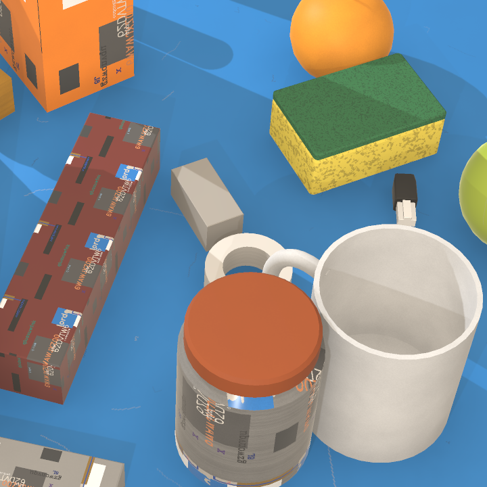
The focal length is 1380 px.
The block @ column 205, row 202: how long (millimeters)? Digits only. 56
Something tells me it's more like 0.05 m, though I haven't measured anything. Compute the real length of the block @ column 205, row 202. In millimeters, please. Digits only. 56
